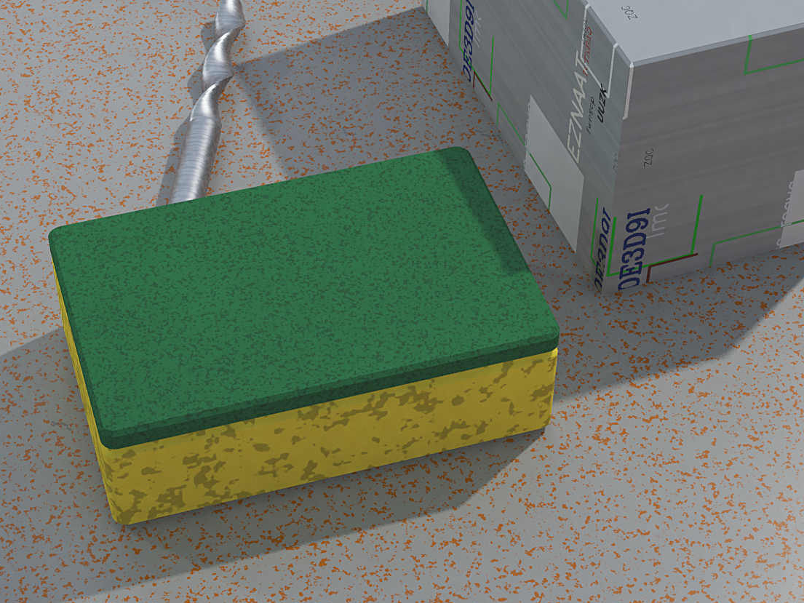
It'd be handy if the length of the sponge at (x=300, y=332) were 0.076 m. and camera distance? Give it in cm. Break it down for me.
Actual size ≈ 10.6 cm
Edges: (77, 379), (531, 273)
Size in pixels = √((531 - 77)² + (379 - 273)²) = 466 px
Focal length ≈ 1890 px
Depth = focal length × actual size / size in pixels = 1890 × 10.6 / 466 = 43.0 cm
